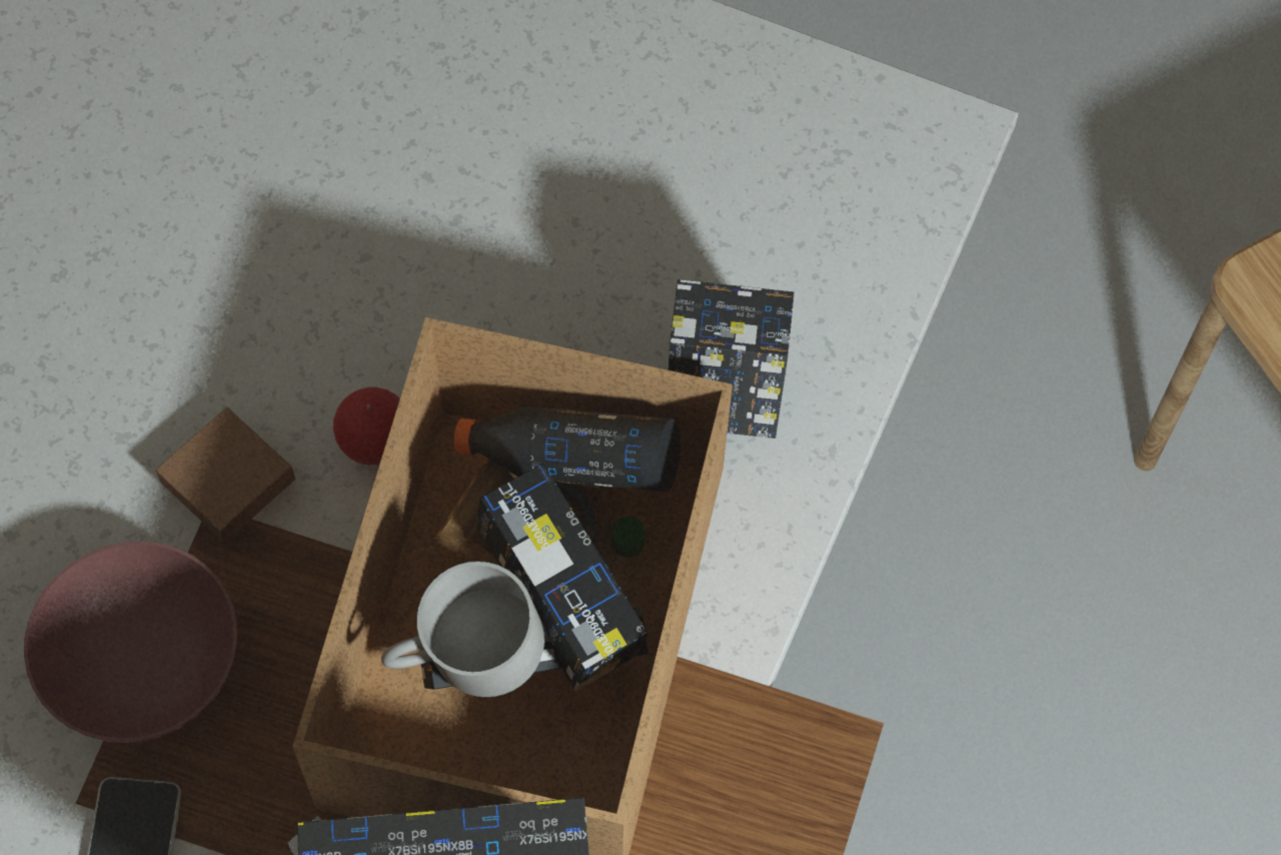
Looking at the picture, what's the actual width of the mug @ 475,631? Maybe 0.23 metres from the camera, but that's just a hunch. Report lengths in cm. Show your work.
Distance ~ 192.7 cm
Opposite edges: (419, 608), (542, 649)
Size in the image = sqrt((542 - 419)**2 + (649 - 608)**2) = 130 px
Focal length ~ 2460 px
Actual size = distance * size in the image / focal length = 192.7 * 130 / 2460 = 10.2 cm
